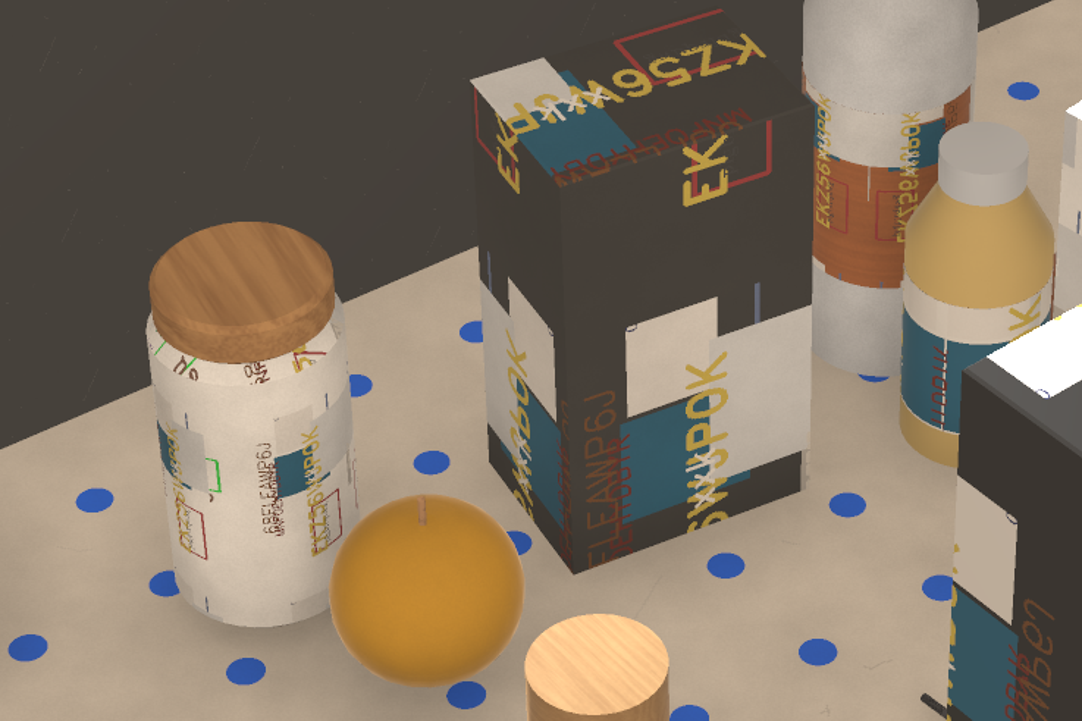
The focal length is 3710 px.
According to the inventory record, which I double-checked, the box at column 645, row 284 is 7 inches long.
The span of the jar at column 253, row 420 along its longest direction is 5 inches.
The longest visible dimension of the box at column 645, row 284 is 7 inches.
